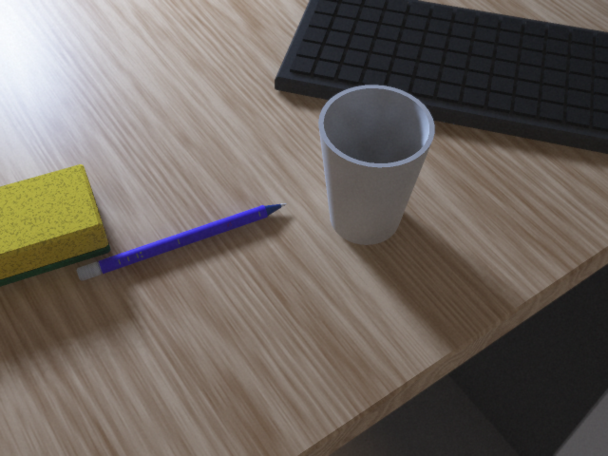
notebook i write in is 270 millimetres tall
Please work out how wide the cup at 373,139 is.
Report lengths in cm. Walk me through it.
Distance from the camera ≈ 41.7 cm
Edge pixels: (321, 144), (415, 182)
Size in pixels = √((415 - 321)² + (182 - 144)²) = 101 px
Focal length ≈ 720 px
Actual size = distance from the camera × size in pixels / focal length = 41.7 × 101 / 720 = 5.8 cm
